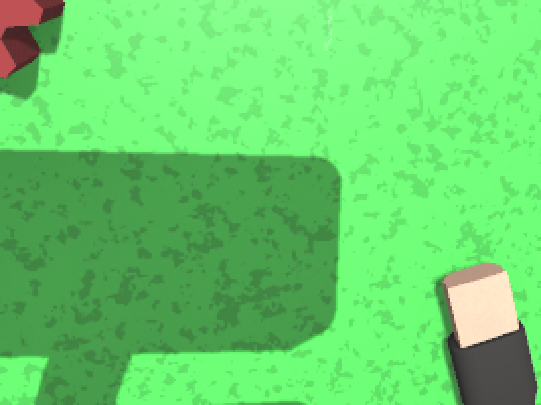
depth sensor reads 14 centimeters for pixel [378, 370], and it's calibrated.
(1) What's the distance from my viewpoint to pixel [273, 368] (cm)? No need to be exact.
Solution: About 14 centimeters
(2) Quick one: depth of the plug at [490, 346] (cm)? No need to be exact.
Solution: About 13 centimeters
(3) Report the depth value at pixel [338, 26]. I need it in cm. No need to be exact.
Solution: About 12 centimeters
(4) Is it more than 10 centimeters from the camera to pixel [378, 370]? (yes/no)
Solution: Yes
